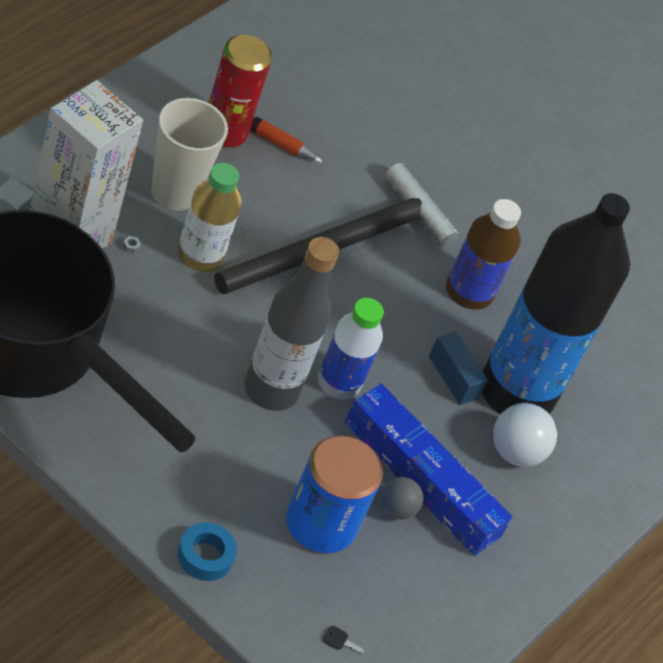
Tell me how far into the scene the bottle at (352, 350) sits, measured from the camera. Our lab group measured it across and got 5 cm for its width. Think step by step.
Real size ≈ 5.0 cm (given)
Opposite edges: (331, 339), (374, 357)
Apparent size = √((374 - 331)² + (357 - 339)²) = 47 px
Focal length ≈ 2230 px
Distance from the camera = focal length × real size / apparent size = 2230 × 5.0 / 47 = 237.2 cm
